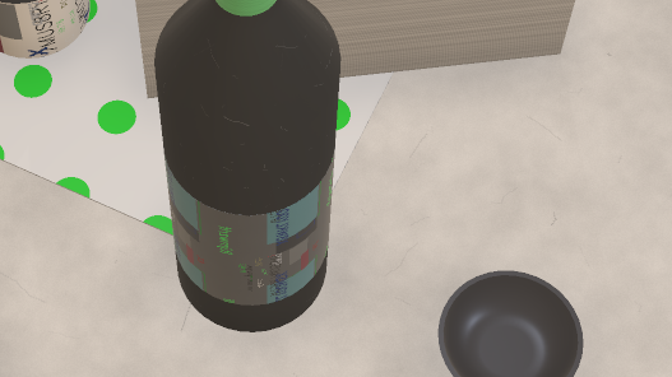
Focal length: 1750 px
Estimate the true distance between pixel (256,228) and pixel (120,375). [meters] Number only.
0.163

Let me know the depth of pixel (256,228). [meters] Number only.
0.885

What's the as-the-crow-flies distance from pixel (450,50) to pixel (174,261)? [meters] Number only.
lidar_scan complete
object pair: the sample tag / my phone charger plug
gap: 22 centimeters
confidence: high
0.215

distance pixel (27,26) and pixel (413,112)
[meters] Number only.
0.242

